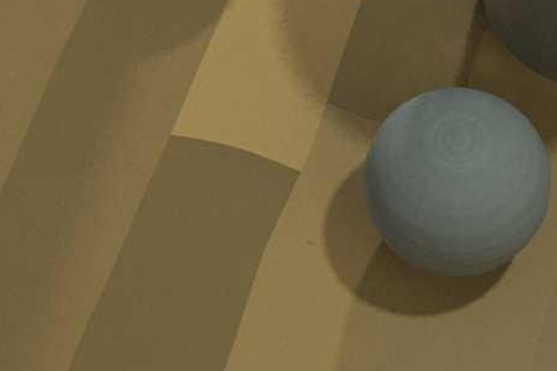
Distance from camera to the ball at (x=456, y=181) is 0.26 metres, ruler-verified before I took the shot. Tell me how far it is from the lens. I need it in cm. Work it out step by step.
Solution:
Distance from the camera = 26.0 cm (as stated)
There's nothing to calculate: the depth is 26.0 cm.
